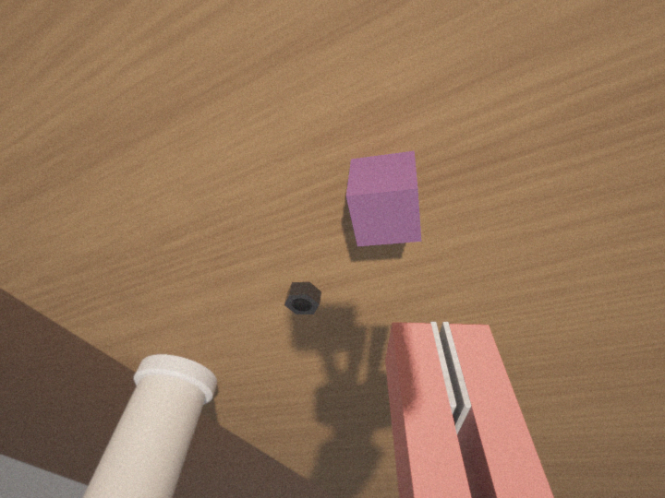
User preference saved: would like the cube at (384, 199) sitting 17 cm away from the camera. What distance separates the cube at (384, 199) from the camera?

20 cm.

